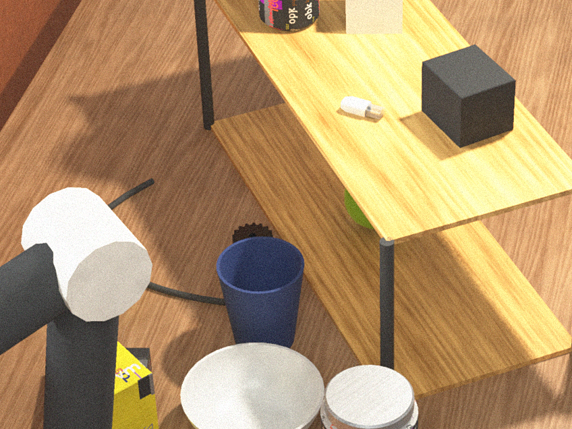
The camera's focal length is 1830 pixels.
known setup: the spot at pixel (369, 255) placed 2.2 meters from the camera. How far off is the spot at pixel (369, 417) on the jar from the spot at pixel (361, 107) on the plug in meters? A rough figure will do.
0.4 meters
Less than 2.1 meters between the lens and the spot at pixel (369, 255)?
no
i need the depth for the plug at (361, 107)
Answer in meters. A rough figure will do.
2 meters
